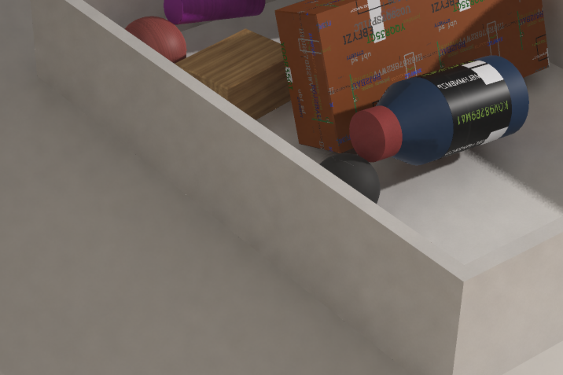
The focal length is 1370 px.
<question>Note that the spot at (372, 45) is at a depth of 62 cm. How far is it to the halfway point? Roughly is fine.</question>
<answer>It works out to 31 cm.</answer>
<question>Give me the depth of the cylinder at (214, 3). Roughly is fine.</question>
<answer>That's 68 cm.</answer>
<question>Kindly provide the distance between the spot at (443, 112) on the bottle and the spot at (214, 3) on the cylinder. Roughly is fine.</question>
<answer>I get 15 cm.</answer>
